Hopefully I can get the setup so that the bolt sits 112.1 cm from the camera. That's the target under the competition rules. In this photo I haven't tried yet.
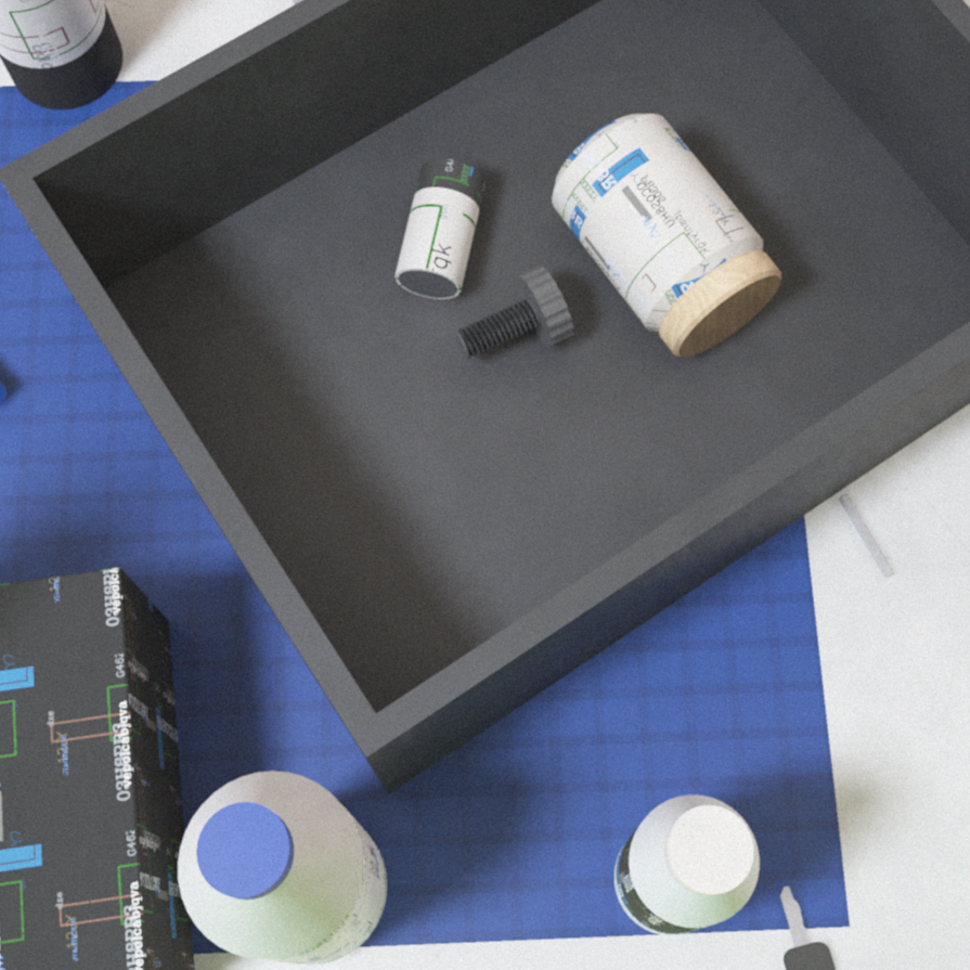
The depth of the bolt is 74.8 cm.
